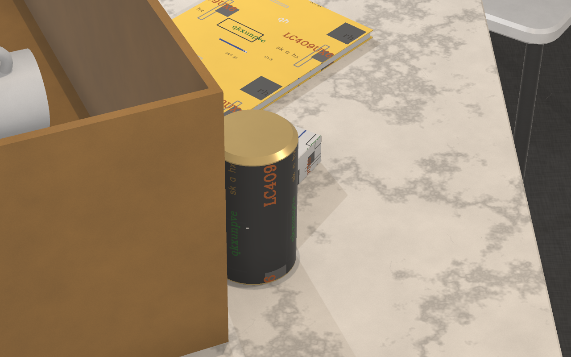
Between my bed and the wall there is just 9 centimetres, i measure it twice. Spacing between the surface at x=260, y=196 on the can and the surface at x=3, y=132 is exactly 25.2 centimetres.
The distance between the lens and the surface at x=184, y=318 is 91.3 centimetres.
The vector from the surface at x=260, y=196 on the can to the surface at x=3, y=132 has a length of 25.2 centimetres.
